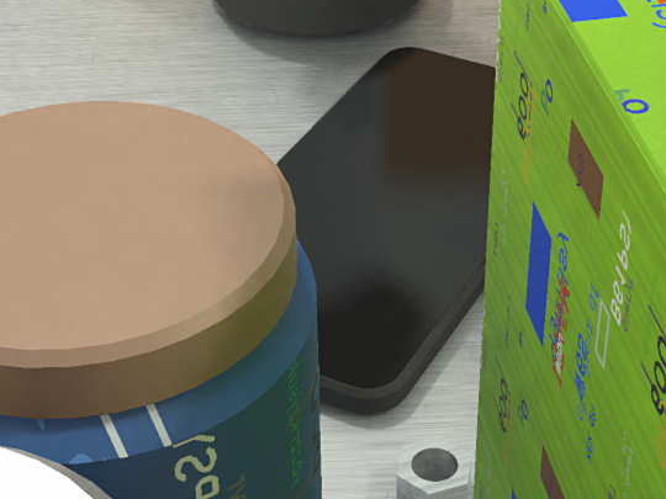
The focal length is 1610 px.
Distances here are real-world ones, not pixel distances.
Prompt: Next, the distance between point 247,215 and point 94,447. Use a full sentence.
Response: A string stretched from point 247,215 to point 94,447 would measure 49 mm.

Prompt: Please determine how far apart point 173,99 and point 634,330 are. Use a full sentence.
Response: Measured in 3D, the distance from point 173,99 to point 634,330 is 310 mm.

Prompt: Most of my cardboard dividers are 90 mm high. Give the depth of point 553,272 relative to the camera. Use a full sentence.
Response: Seen from the camera, point 553,272 lies at a depth of 252 mm.

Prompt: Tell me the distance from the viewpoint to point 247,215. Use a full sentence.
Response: The camera is separated from point 247,215 by 282 mm.

